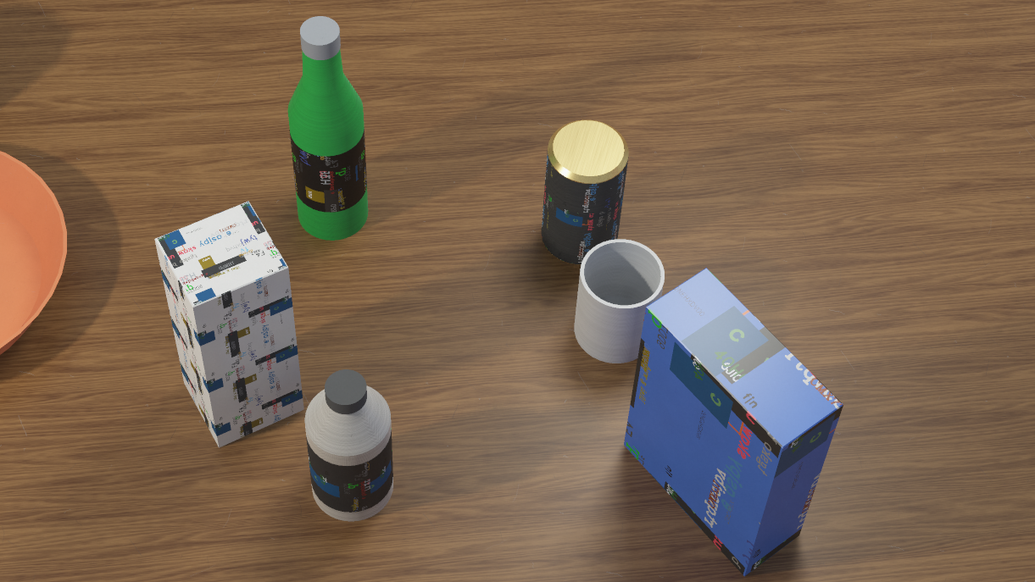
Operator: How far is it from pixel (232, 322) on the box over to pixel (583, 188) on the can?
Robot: Straight line: 0.31 metres.
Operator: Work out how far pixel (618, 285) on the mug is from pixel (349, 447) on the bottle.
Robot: Close to 0.31 metres.
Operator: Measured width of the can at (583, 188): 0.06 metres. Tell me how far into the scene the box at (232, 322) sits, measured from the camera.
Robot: It's 1.26 metres away.
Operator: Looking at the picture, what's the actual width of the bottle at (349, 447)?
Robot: 0.06 metres wide.
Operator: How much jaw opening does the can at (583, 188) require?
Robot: You said it's 0.06 metres.
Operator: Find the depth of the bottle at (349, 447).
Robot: It's 1.27 metres away.
